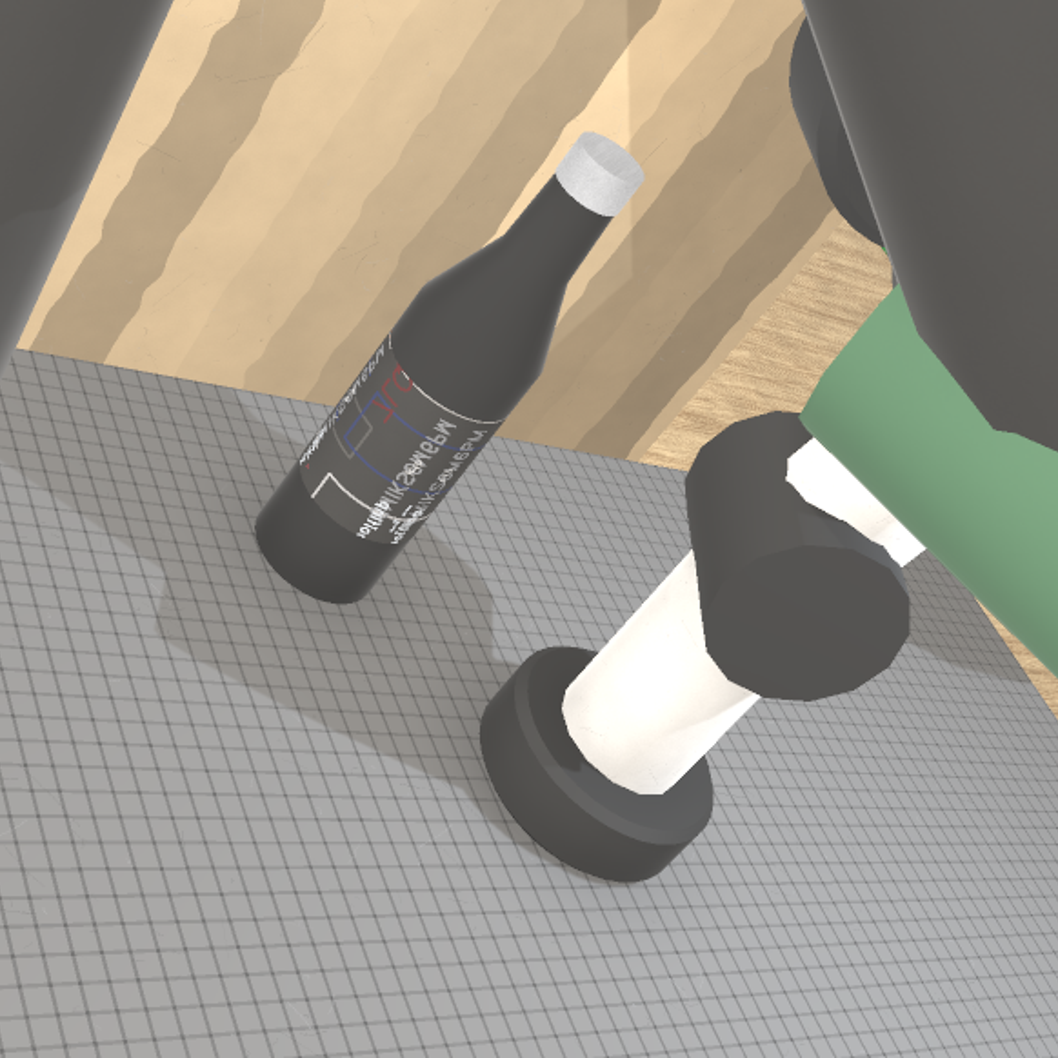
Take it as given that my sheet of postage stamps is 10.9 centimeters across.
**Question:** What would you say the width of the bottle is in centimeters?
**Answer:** 5.8 centimeters

